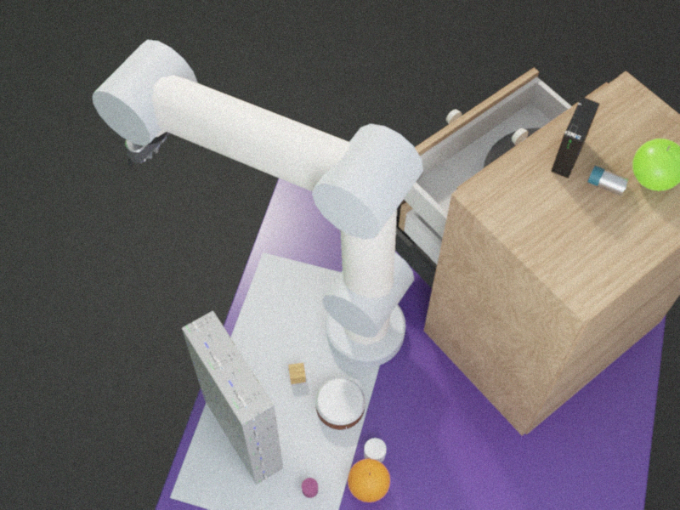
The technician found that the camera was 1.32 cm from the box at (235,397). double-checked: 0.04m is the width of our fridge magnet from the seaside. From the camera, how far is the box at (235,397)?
1.32 cm can't be right. It looks like about 1.32m.
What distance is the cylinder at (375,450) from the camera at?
The depth is 1.56m.
